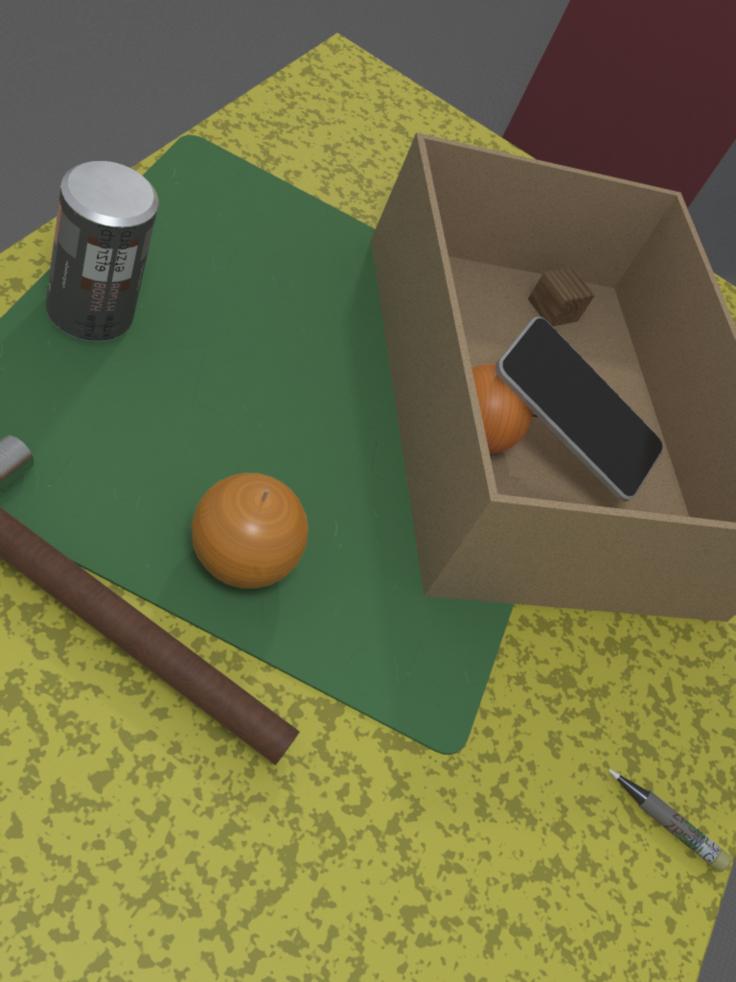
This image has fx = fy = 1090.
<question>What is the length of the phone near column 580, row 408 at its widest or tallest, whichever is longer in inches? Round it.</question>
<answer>I'd say 6 in.</answer>
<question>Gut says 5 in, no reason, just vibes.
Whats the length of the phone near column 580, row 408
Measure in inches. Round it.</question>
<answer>It comes to about 6 in.</answer>
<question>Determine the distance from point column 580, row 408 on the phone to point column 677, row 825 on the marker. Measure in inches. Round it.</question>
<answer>About 12 in.</answer>
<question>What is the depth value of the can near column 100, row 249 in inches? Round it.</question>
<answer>Its depth is about 29 in.</answer>
